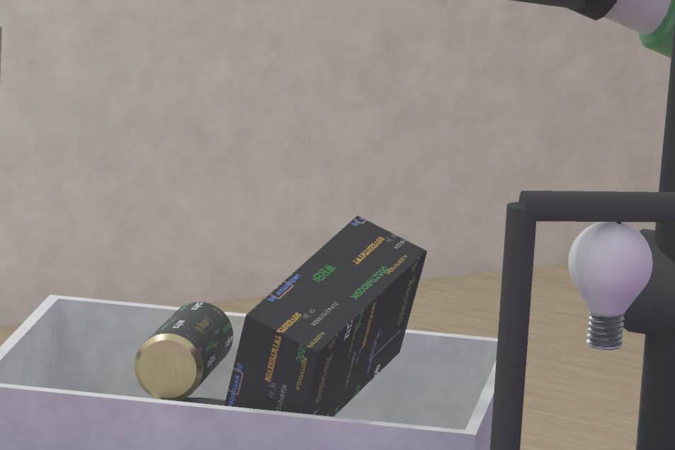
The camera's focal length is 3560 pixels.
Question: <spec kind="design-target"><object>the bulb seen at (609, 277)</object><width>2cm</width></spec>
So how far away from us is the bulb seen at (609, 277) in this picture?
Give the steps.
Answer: Physical size ≈ 4.8 cm
Endpoints: (575, 285), (645, 285)
Apparent size = 645 - 575 = 70 px
Depth = focal length × physical size / apparent size = 3560 × 4.8 / 70 = 244.1 cm
